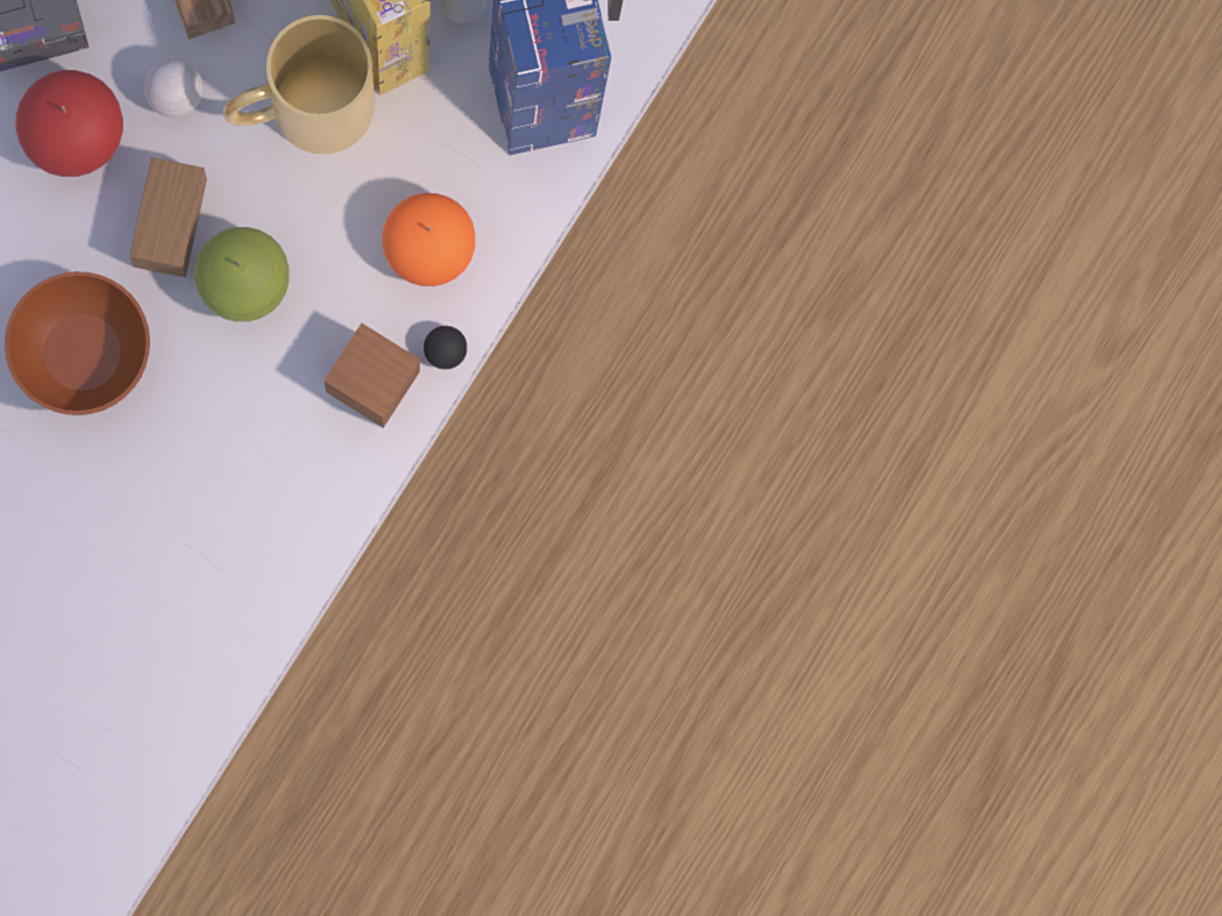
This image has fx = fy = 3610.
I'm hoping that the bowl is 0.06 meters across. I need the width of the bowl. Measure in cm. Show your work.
Depth ≈ 259.4 cm
Edge pixels: (5, 343), (149, 343)
Apparent size = 149 − 5 = 144 px
True size = depth × apparent size / focal length = 259.4 × 144 / 3610 = 10.3 cm
